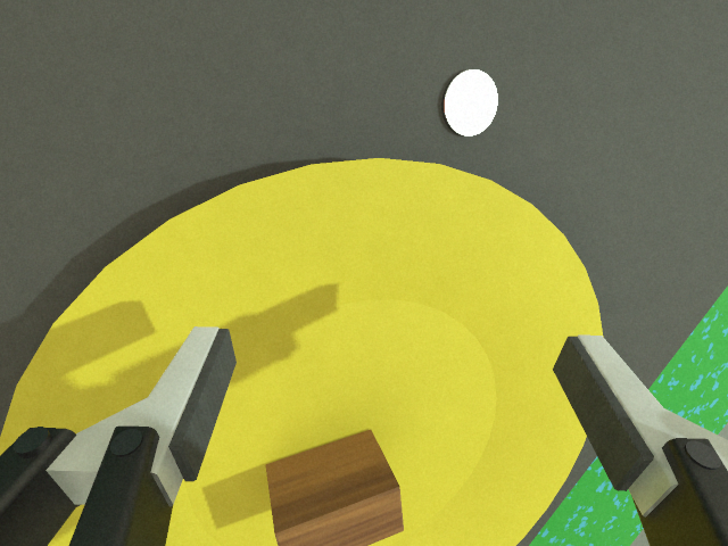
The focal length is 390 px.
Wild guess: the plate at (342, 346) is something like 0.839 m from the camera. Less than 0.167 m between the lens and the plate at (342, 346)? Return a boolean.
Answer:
True
